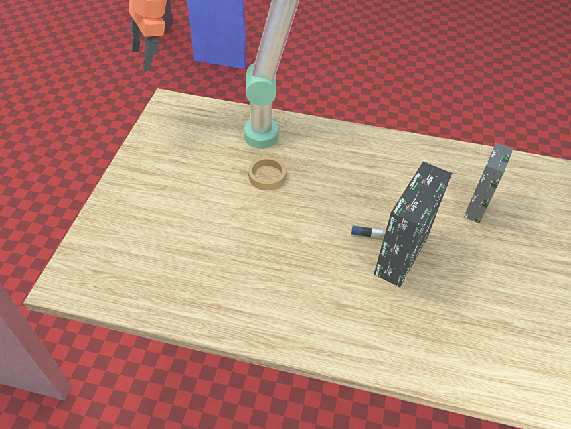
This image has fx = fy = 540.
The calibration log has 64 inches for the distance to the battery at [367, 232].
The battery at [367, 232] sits 64 inches from the camera.
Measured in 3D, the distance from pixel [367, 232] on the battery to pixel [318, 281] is 8.6 inches.
